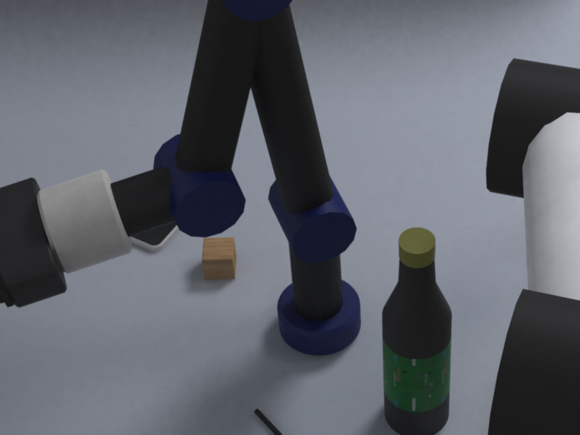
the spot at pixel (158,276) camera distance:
144.4 centimetres.
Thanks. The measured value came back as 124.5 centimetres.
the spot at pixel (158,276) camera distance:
124.5 centimetres.
